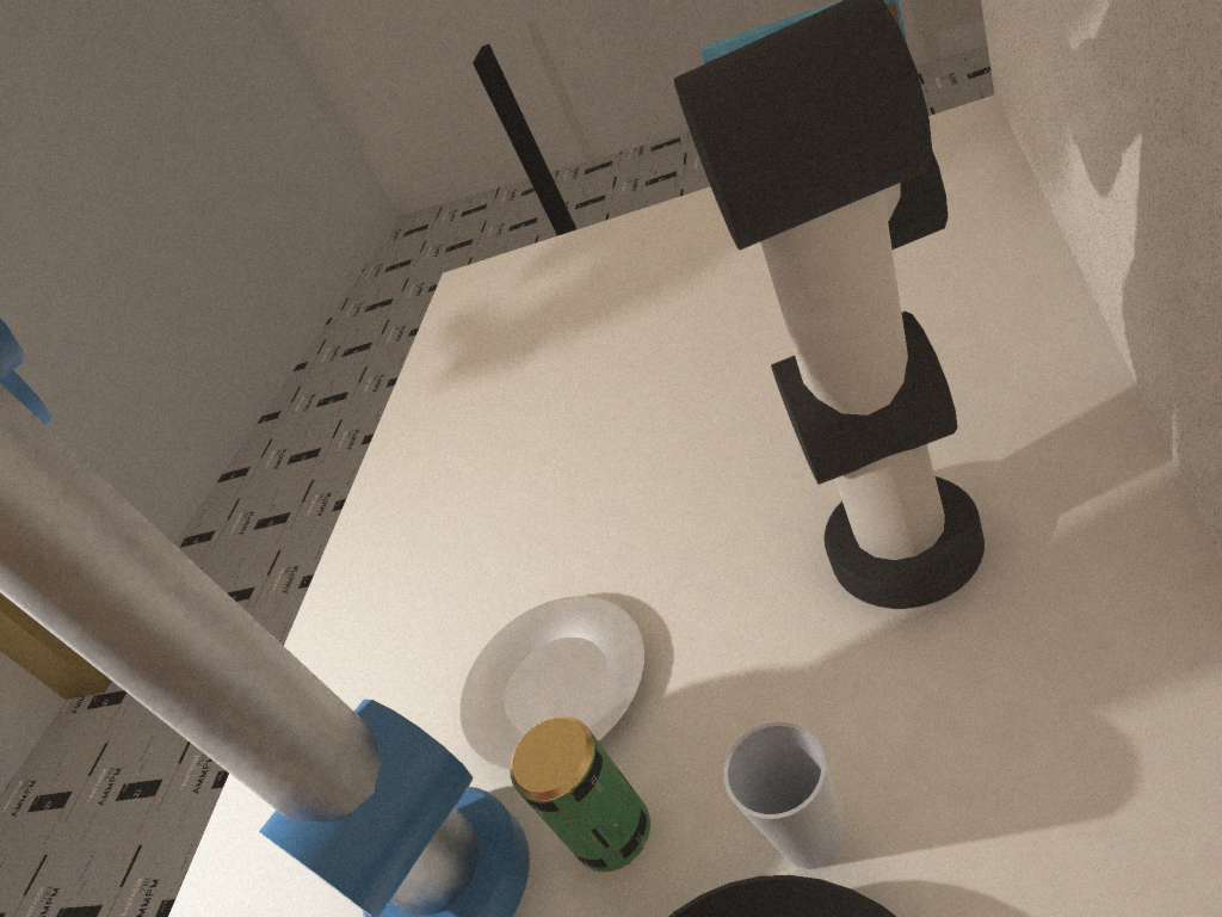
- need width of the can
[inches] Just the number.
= 2.5
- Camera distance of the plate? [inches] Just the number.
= 34.9
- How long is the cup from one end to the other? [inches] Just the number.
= 4
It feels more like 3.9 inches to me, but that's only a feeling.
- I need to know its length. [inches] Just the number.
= 4
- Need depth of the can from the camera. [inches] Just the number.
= 25.9
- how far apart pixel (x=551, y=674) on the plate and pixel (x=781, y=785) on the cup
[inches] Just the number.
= 10.7
